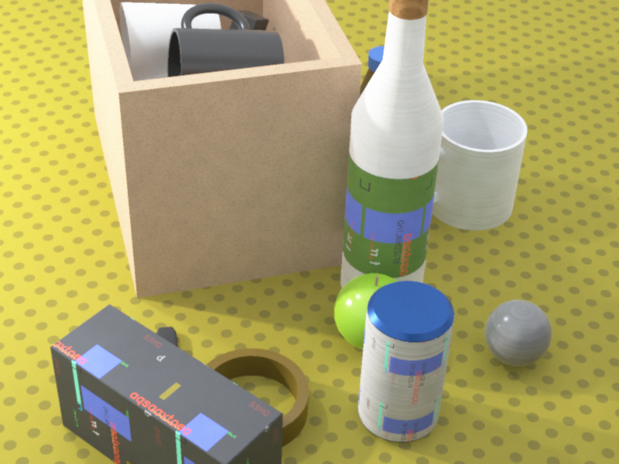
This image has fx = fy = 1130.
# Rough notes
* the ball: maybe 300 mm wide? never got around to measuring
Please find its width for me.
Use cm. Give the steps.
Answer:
Distance from the camera ≈ 95.0 cm
Endpoints: (494, 309), (541, 356)
Size in the image = sqrt((541 - 494)^2 + (356 - 309)^2) = 66 px
Actual size = distance from the camera * size in the image / focal length = 95.0 * 66 / 1130 = 5.5 cm
